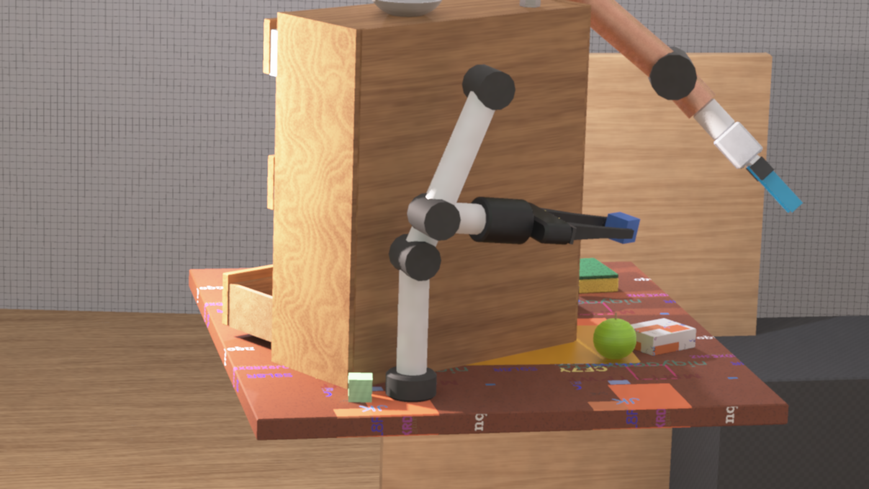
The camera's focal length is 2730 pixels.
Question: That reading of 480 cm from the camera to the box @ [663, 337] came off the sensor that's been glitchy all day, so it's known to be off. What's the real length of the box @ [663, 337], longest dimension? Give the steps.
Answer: Distance from the camera: about 398.0 cm
Opposite edges: (636, 341), (696, 329)
Span in pixels = sqrt((696 - 636)^2 + (341 - 329)^2) = 61 px
True span = distance from the camera * span in pixels / focal length = 398.0 * 61 / 2730 = 8.9 cm
